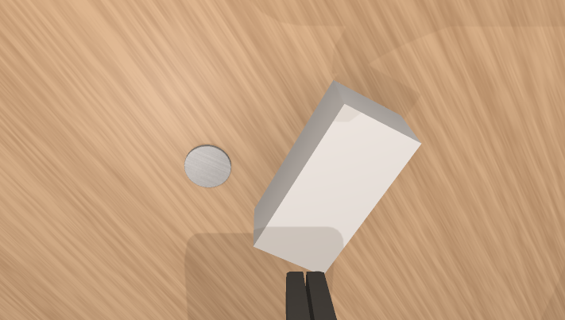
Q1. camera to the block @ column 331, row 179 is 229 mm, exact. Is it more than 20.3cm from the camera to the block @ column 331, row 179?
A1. yep

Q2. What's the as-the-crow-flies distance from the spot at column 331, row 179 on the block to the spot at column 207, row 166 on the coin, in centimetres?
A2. The distance from the spot at column 331, row 179 on the block to the spot at column 207, row 166 on the coin is 7.4cm.

